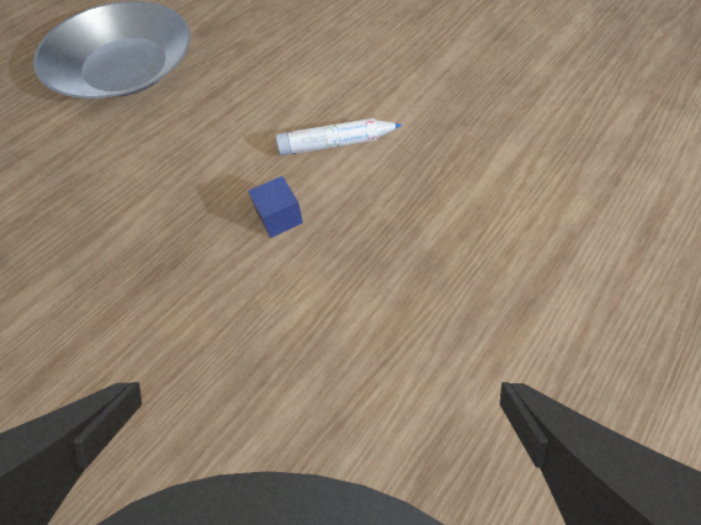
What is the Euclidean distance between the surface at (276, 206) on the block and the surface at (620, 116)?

I get 33.1 cm.

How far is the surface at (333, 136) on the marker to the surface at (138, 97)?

roughly 20.3 cm

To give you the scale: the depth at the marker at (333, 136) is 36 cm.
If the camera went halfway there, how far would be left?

It works out to 18 cm.

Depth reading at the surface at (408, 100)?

That's 40.2 cm.

